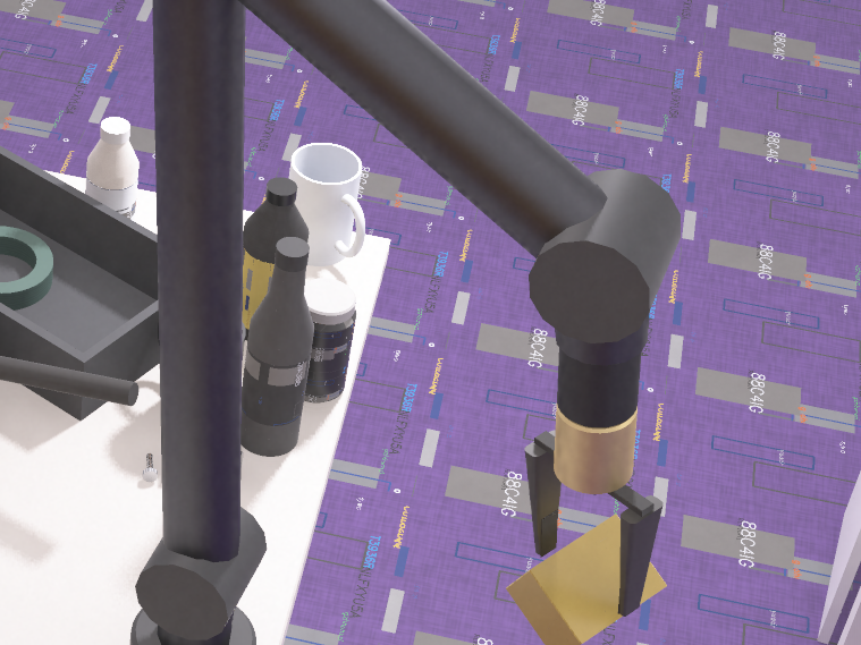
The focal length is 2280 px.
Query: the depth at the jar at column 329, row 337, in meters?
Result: Approximately 2.17 meters
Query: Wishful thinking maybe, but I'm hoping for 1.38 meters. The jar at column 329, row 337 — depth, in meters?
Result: Approximately 2.17 meters
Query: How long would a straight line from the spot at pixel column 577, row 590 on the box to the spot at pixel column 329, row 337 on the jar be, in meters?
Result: Approximately 0.53 meters
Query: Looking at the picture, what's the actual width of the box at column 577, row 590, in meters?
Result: Approximately 0.08 meters
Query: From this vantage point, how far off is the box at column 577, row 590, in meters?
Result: Approximately 1.71 meters
